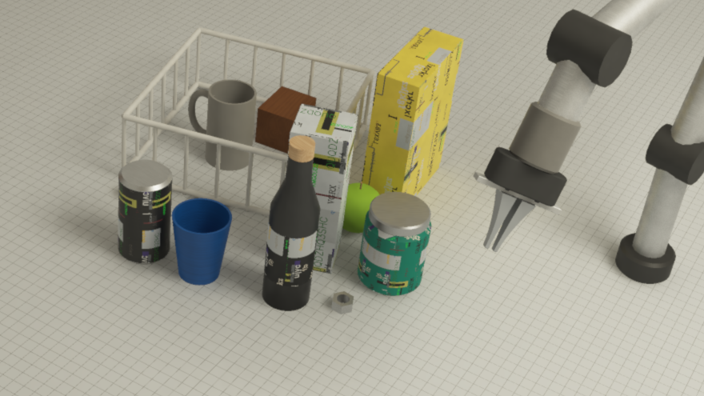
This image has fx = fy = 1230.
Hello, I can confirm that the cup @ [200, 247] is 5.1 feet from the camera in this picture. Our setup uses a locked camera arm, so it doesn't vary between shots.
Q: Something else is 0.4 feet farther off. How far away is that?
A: That would be 5.5 feet.
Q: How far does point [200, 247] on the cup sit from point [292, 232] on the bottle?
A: 0.4 feet
